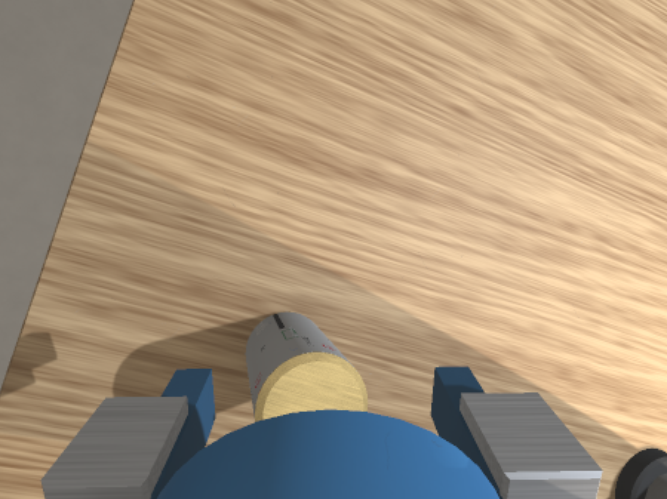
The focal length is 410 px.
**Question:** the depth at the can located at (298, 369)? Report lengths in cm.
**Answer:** 22.7

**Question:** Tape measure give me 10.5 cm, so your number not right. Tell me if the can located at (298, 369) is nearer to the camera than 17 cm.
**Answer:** Yep.

